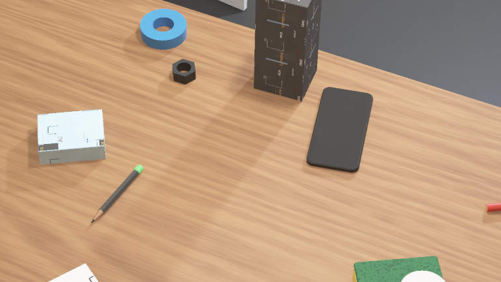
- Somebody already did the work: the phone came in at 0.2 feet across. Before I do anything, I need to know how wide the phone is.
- No need to estimate: it's 0.2 feet.
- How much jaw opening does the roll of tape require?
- 0.2 feet
